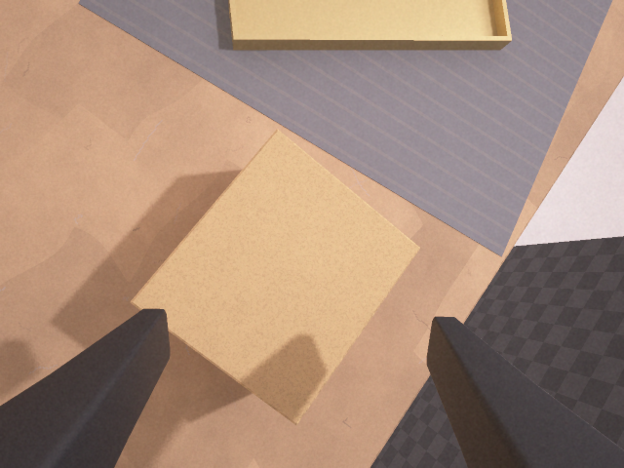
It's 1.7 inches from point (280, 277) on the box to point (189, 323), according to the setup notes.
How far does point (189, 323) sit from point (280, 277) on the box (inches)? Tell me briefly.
1.7 inches
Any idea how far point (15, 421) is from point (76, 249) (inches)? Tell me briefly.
I get 6.6 inches.
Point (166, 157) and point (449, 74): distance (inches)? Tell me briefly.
Straight line: 8.1 inches.
